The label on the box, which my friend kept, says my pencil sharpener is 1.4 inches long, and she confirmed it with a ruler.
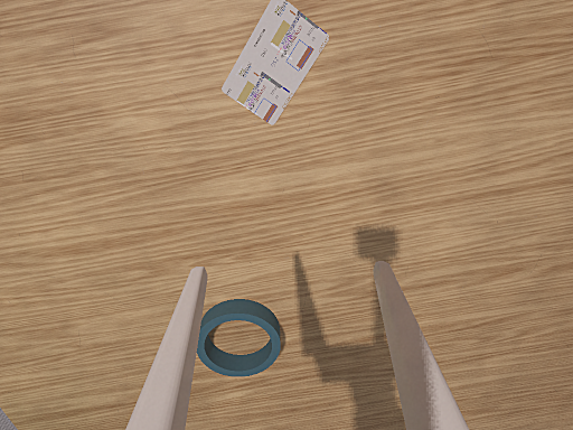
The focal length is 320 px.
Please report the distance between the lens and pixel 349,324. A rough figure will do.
15 inches.
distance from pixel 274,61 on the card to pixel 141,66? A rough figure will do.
4 inches.
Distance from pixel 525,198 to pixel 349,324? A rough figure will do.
9 inches.
